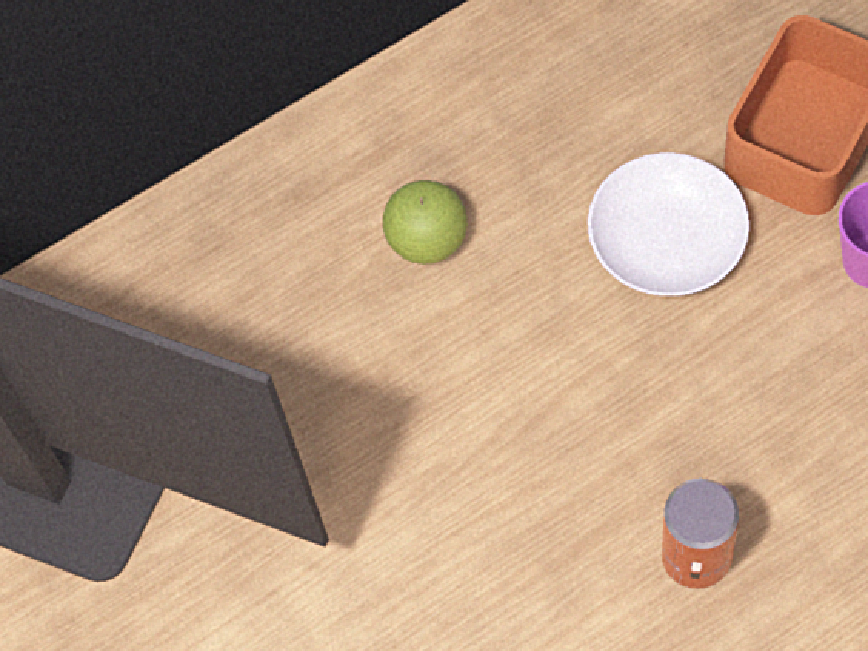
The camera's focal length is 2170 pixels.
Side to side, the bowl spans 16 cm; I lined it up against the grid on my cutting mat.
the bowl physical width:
16 cm
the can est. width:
6 cm
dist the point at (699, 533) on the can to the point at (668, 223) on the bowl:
39 cm
